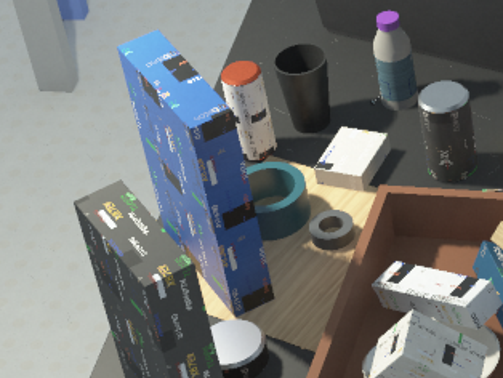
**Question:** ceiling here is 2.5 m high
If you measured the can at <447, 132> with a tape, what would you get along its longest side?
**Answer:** The overall length of the can at <447, 132> works out to 0.13 m.

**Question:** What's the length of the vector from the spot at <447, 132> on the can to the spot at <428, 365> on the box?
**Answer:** The distance from the spot at <447, 132> on the can to the spot at <428, 365> on the box is 0.5 m.

